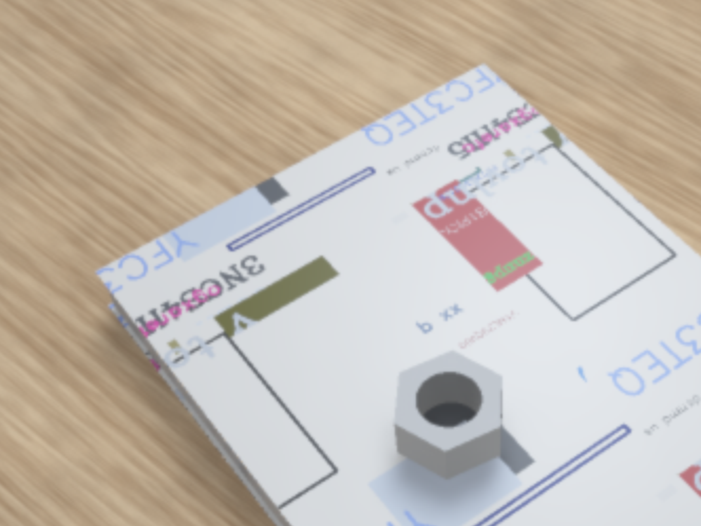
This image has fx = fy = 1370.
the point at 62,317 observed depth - 0.496 meters
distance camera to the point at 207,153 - 0.542 meters
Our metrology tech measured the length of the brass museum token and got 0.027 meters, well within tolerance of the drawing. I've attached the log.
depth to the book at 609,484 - 0.411 meters
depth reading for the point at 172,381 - 0.473 meters
